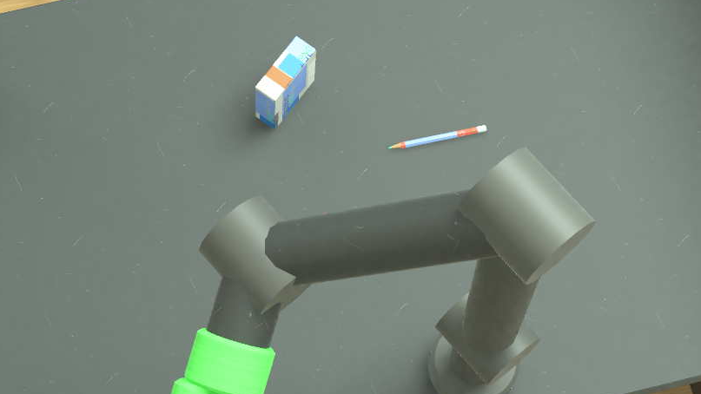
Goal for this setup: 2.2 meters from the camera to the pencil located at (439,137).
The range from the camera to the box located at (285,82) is 1.94 meters.
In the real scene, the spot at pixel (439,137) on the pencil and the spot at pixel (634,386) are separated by 0.34 meters, point to point.
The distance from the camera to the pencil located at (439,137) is 2.01 meters.
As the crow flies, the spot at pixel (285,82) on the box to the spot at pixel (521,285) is 0.53 meters.
